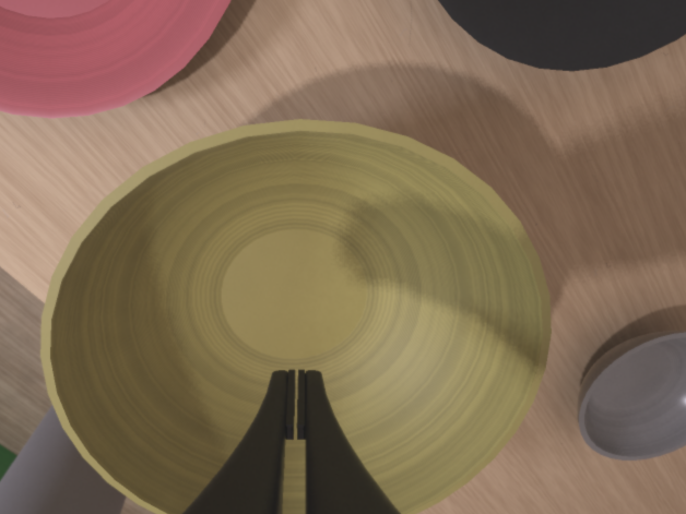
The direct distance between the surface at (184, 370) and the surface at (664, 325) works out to 10 inches.
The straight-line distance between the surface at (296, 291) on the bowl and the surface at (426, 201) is 3 inches.
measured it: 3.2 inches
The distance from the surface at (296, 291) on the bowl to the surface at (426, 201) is 3.2 inches.
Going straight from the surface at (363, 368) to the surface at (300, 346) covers 1.4 inches.
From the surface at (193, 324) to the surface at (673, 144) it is 9.9 inches.
